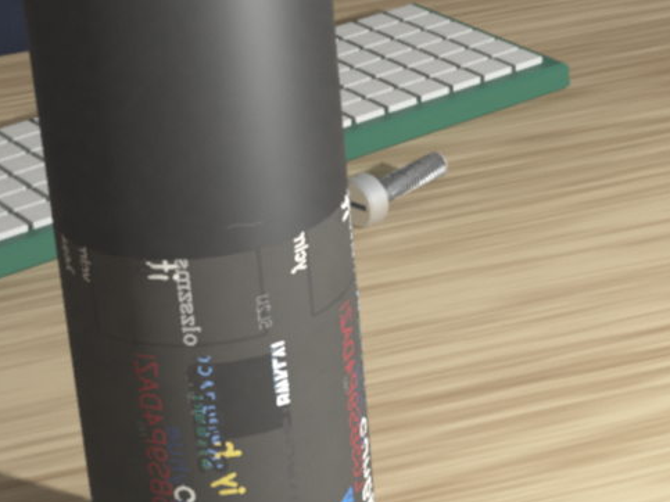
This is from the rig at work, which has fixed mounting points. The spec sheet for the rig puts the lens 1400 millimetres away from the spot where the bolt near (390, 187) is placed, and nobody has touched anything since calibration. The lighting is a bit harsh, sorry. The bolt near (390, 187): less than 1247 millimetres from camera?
no
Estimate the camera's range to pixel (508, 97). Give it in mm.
1544
